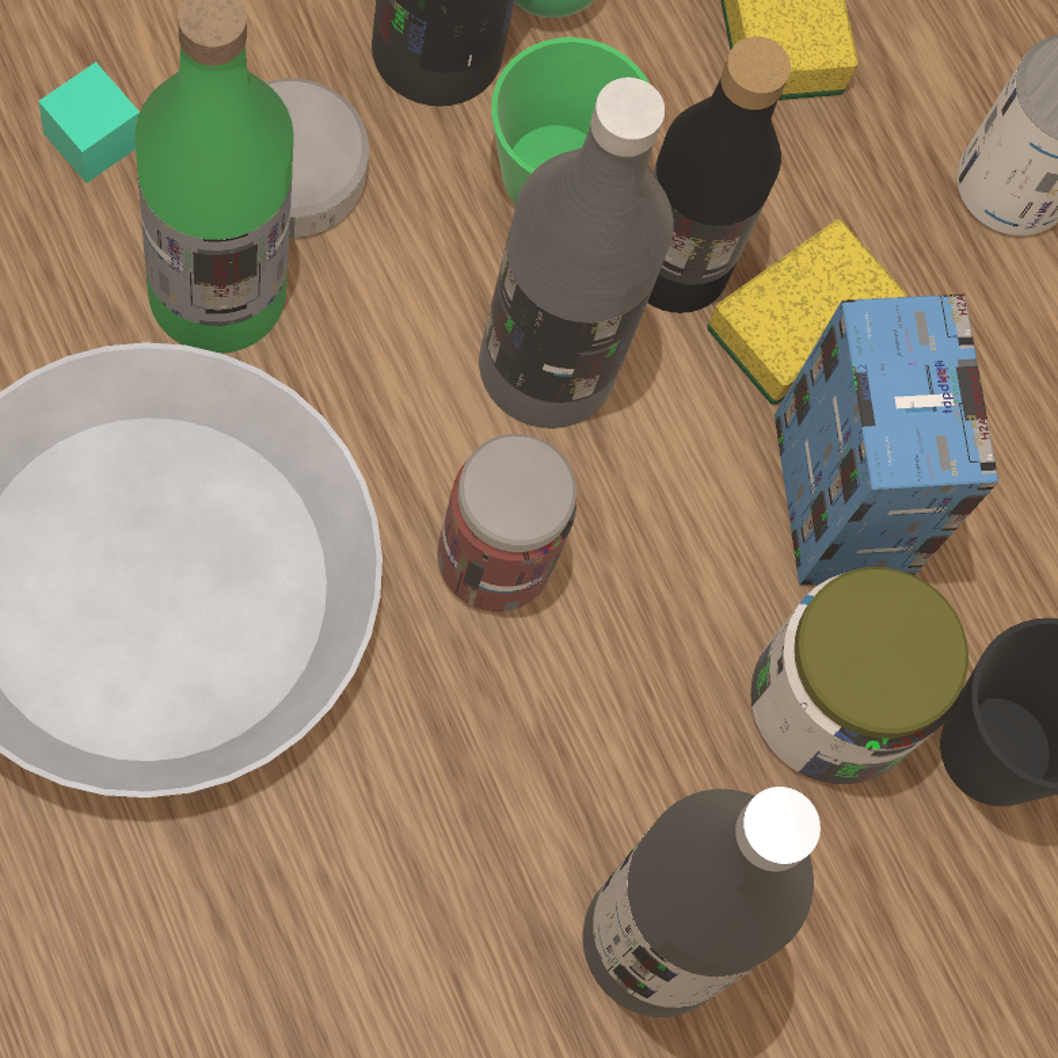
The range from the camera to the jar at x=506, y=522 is 1.183 m.
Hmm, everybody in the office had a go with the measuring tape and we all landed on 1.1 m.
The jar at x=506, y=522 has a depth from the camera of 1.1 m.
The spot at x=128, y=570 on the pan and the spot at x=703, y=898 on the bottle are 0.363 m apart.
